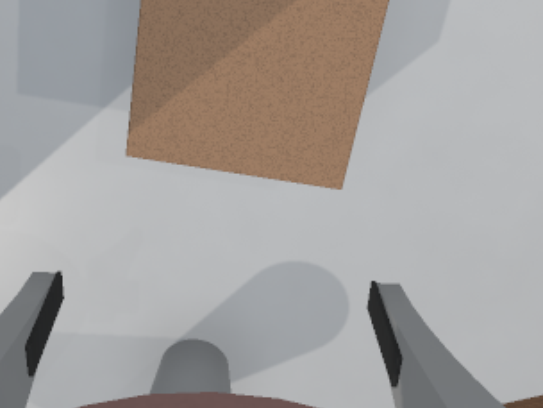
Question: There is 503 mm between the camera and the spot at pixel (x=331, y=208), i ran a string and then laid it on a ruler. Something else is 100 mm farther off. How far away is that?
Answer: 603 mm

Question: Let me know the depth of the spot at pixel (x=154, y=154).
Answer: 371 mm

